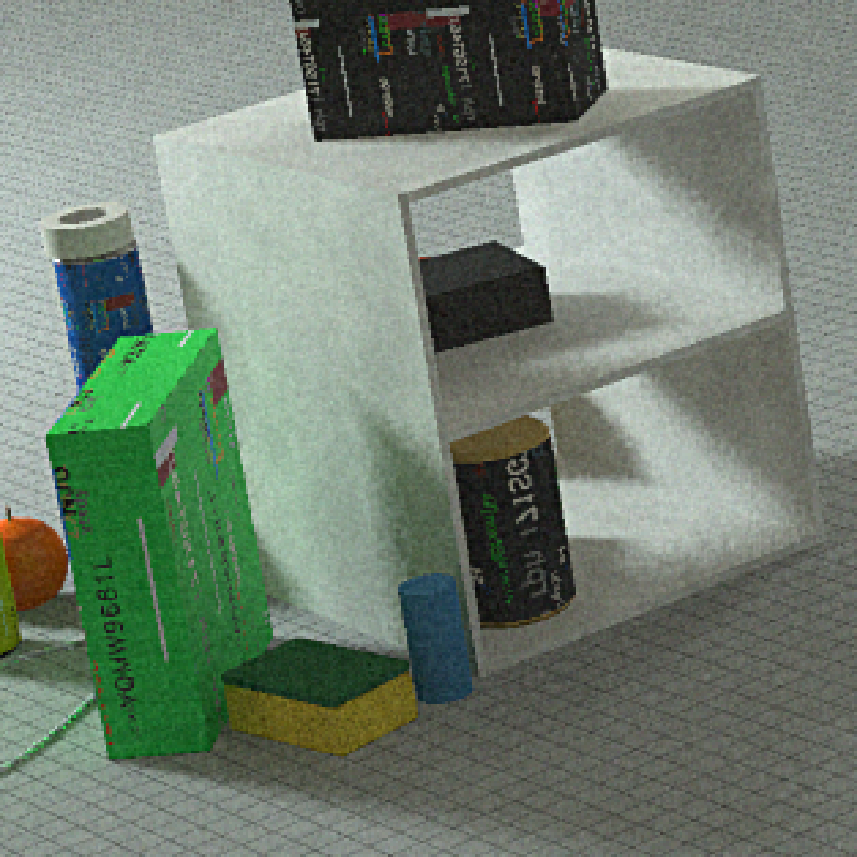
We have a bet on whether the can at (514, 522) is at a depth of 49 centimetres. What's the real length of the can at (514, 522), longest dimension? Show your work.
Distance from the camera: about 260.1 cm
Edge pixels: (498, 425), (530, 622)
Size in the image = sqrt((530 - 498)^2 + (622 - 425)^2) = 200 px
Focal length: about 4470 px
Actual size = distance from the camera * size in the image / focal length = 260.1 * 200 / 4470 = 11.6 cm
